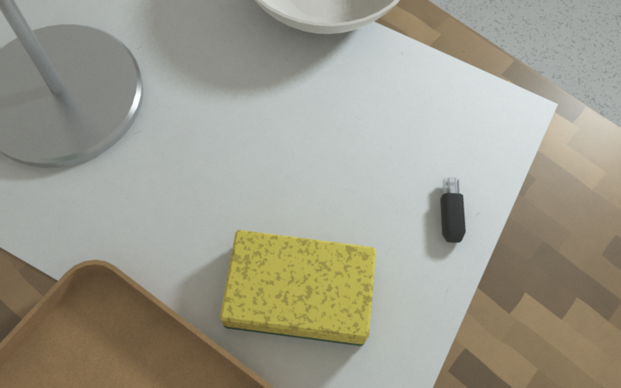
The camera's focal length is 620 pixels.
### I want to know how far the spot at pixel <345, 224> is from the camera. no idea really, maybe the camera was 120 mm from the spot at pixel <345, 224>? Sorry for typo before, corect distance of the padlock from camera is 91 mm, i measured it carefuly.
494 mm

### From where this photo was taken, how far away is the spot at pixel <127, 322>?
454 mm

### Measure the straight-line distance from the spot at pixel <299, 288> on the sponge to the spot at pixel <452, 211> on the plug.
137 mm

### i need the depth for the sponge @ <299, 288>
442 mm

